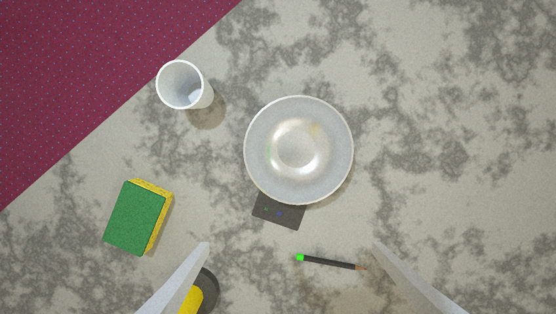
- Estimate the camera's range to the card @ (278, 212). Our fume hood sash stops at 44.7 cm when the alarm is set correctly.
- 42.5 cm
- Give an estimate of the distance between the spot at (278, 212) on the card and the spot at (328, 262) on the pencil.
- 12.1 cm
